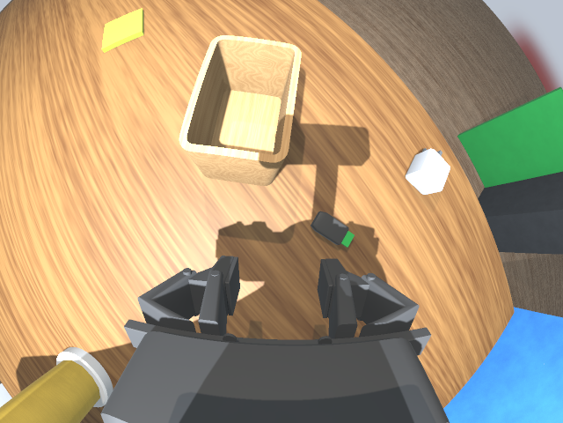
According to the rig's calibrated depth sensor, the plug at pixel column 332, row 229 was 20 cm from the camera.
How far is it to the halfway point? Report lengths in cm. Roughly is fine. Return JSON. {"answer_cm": 10}
